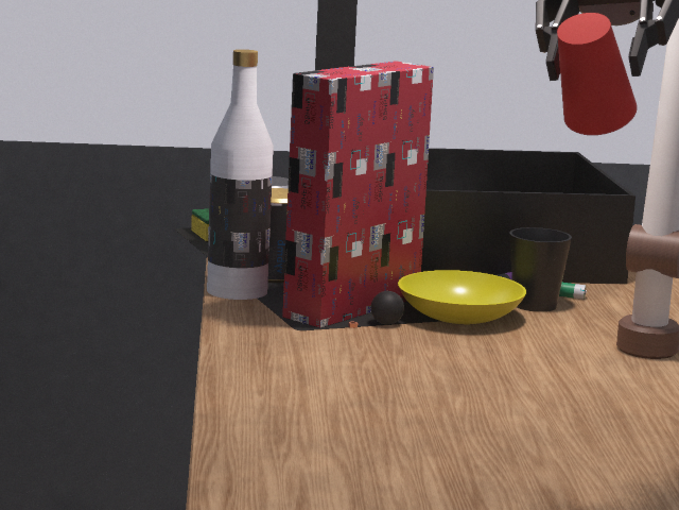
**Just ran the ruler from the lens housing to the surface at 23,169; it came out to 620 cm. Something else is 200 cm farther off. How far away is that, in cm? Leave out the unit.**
820

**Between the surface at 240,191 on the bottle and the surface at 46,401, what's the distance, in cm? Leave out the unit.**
186

